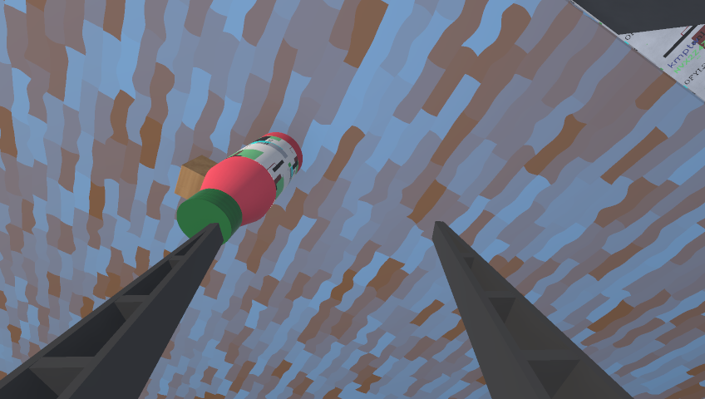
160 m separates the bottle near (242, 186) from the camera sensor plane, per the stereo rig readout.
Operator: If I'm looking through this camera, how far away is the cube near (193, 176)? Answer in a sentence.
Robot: I'd say 234 millimeters.
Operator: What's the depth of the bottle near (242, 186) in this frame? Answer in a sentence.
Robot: I think there's been a mix-up: it looks like 159 millimeters, not 160 m.
